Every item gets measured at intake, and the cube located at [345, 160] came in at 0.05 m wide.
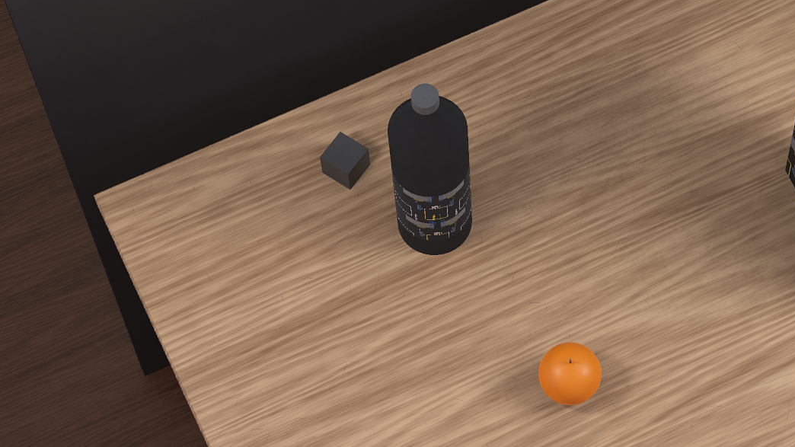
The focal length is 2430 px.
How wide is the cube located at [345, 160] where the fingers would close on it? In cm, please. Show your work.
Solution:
True span ≈ 5.0 cm (from the question)
No estimate is needed, so the answer is 5.0 cm.
